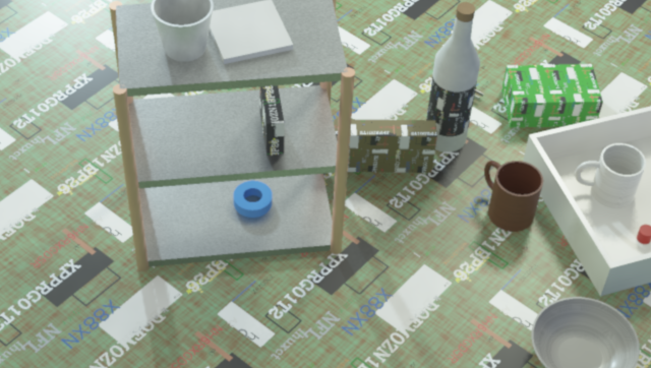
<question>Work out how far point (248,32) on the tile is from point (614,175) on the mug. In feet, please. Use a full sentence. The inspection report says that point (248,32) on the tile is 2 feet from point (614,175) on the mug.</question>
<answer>The segment joining point (248,32) on the tile and point (614,175) on the mug has a length of 2 feet.</answer>
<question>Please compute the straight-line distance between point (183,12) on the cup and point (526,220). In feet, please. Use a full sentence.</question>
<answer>The Euclidean distance from point (183,12) on the cup to point (526,220) measures 2 feet.</answer>
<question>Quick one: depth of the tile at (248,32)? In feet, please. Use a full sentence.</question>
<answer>The depth of the tile at (248,32) is 5 feet.</answer>
